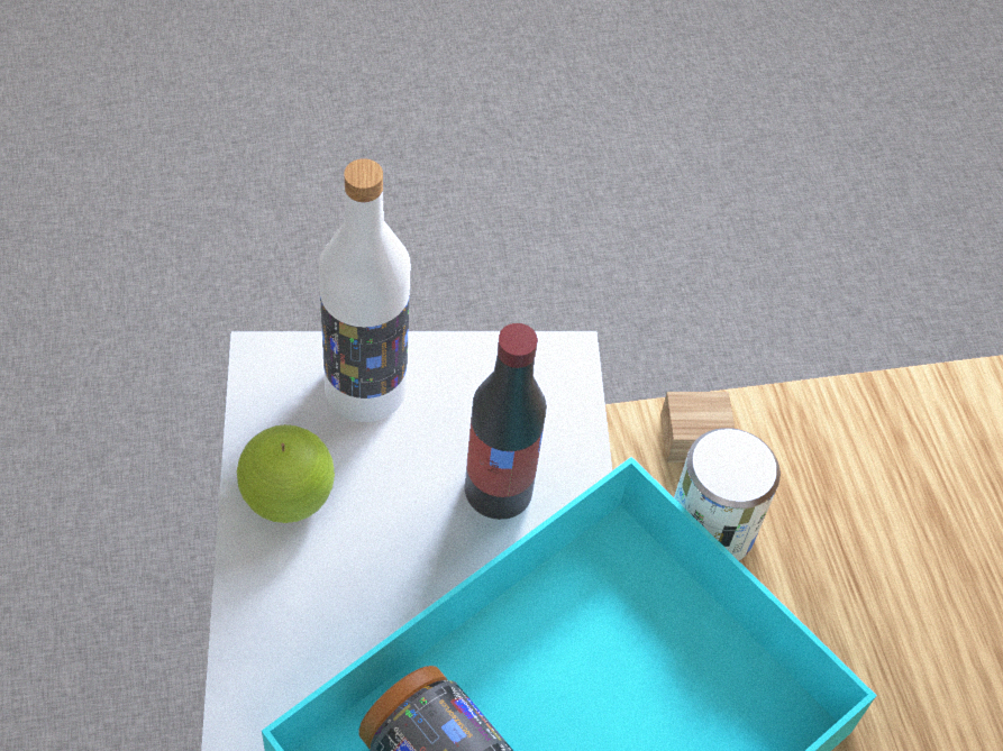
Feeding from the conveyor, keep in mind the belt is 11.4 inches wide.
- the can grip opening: 2.8 inches.
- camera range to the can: 47.1 inches.
